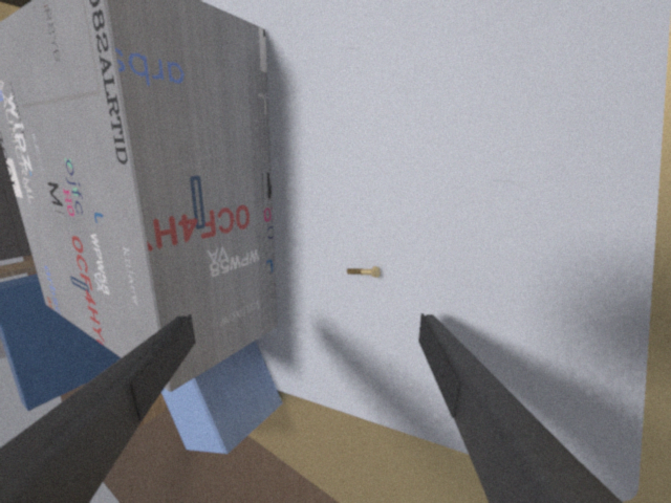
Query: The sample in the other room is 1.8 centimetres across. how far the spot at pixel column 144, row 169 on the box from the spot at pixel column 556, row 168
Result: 13.7 centimetres
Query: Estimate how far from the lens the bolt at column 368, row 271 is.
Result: 14.2 centimetres
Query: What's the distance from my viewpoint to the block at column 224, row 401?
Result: 17.8 centimetres
